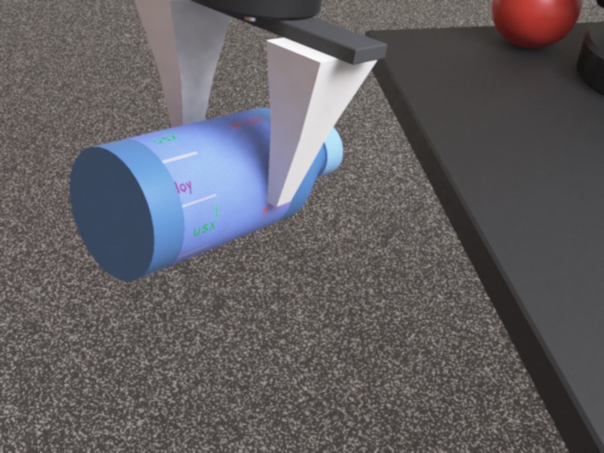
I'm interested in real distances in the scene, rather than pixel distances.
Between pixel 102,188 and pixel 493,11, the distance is 51 cm.
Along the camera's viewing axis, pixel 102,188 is 28 cm out.
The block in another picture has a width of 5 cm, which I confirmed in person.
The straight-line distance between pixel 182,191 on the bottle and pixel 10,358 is 149 cm.
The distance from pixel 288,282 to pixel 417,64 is 121 cm.
